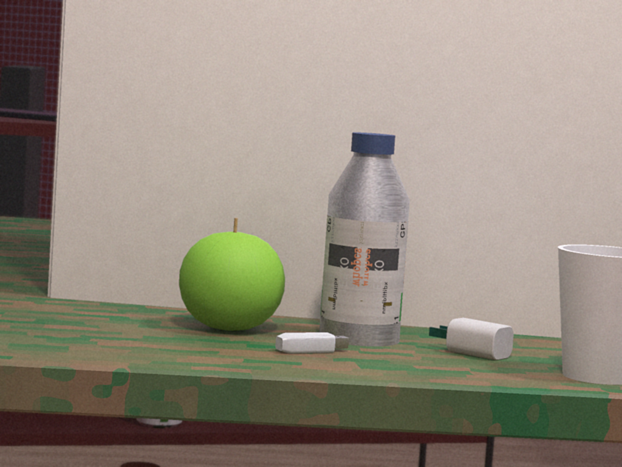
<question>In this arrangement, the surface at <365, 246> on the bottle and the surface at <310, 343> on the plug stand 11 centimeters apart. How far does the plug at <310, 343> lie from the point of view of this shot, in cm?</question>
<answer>That's 143.1 centimeters.</answer>
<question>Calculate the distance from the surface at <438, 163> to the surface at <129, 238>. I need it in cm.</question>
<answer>It comes to 31.6 centimeters.</answer>
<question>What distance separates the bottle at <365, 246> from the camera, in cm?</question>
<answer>148.3 centimeters from the camera.</answer>
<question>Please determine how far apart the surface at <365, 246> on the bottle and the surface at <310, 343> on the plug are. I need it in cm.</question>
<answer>I'll go with the given 11 centimeters.</answer>
